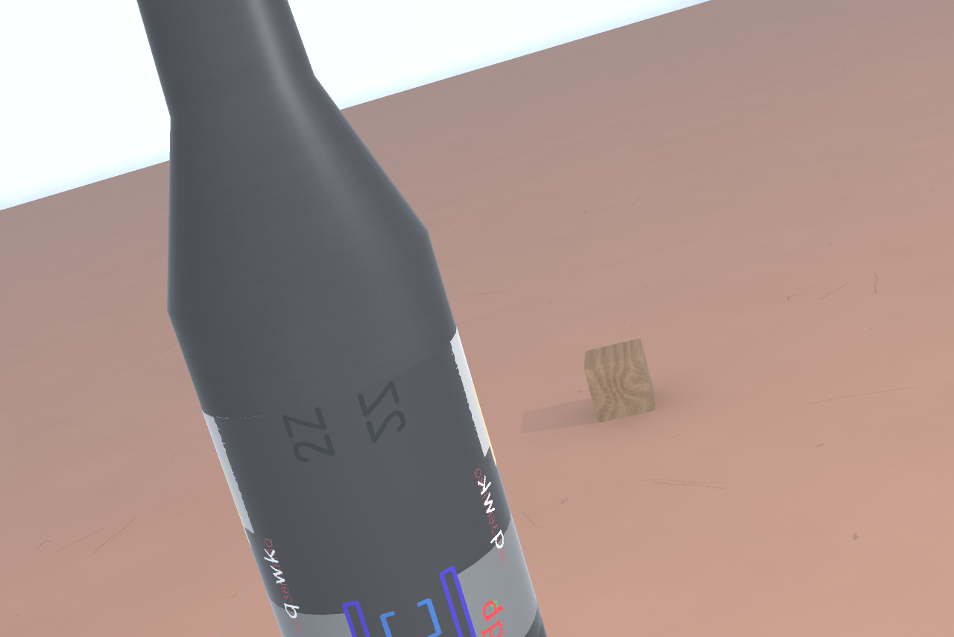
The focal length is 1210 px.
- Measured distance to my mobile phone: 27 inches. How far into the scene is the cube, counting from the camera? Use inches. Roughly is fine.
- 20 inches
